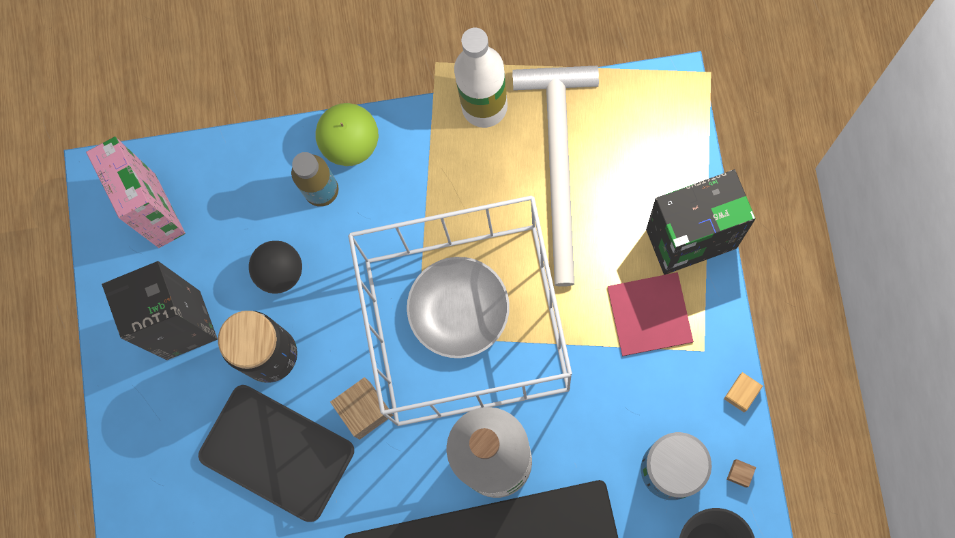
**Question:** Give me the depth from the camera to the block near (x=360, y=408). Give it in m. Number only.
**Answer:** 1.61

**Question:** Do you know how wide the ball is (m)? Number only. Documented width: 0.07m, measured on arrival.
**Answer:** 0.07

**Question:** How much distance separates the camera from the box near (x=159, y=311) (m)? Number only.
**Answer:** 1.61

